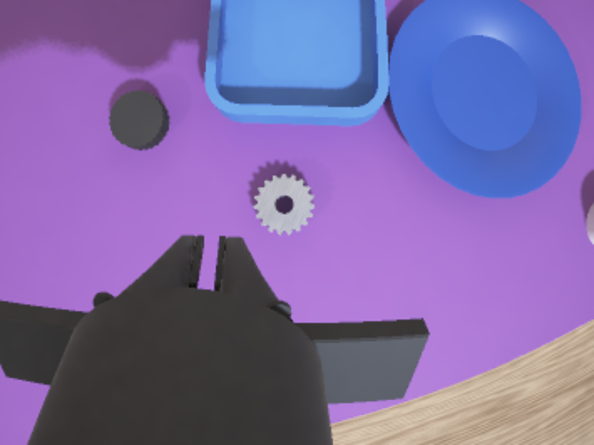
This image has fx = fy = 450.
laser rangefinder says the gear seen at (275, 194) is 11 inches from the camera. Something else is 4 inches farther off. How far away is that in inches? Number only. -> 15
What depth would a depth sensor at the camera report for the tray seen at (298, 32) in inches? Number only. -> 11.3
